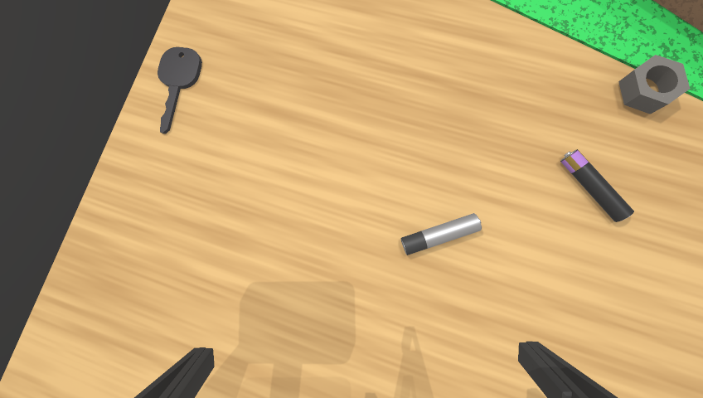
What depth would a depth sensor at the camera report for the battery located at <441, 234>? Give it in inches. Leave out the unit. 8
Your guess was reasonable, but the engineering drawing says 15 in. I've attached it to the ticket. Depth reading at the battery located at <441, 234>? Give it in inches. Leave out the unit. 15
